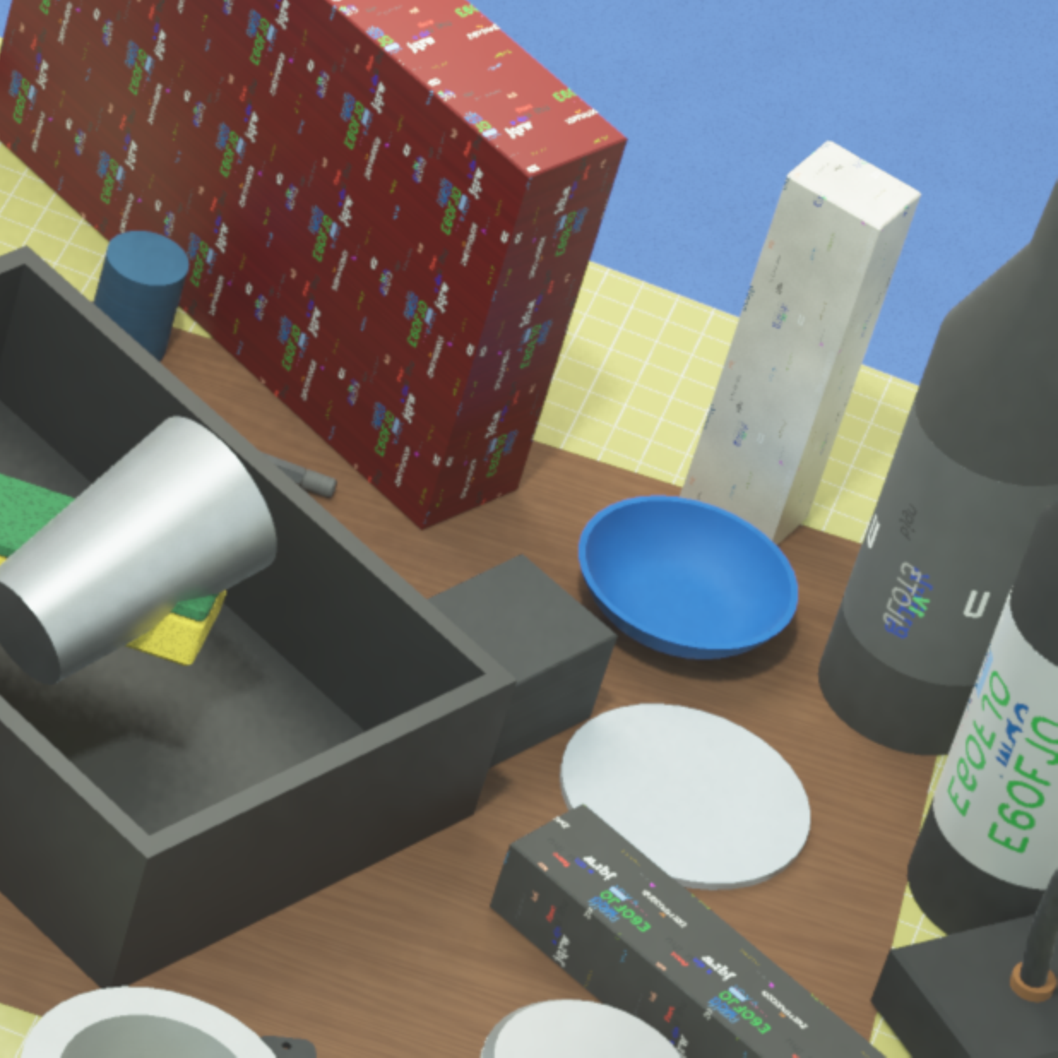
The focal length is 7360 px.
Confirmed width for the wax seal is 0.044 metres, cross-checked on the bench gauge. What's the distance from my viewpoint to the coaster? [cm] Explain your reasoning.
True size ≈ 10.2 cm
Opposite edges: (587, 724), (793, 859)
Size in pixels = sqrt((793 - 587)^2 + (859 - 724)^2) = 246 px
Distance = focal length * true size / size in pixels = 7360 * 10.2 / 246 = 305.2 cm
